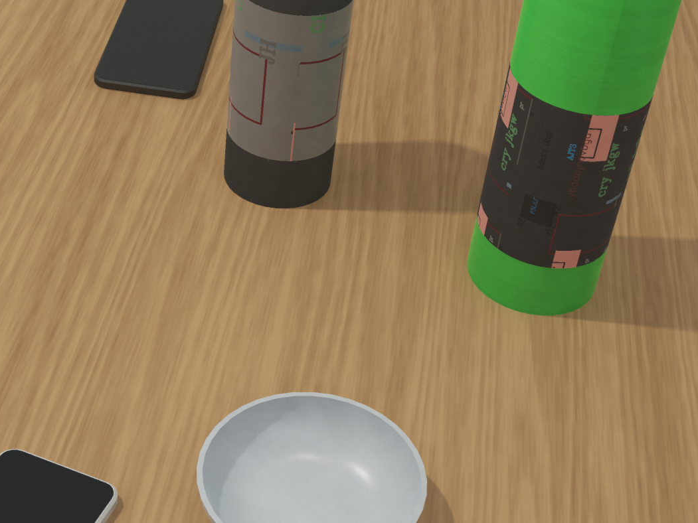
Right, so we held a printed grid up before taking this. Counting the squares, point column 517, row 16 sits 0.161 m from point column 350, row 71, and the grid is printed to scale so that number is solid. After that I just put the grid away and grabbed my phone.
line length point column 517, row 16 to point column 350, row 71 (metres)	0.161
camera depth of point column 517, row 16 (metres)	0.984
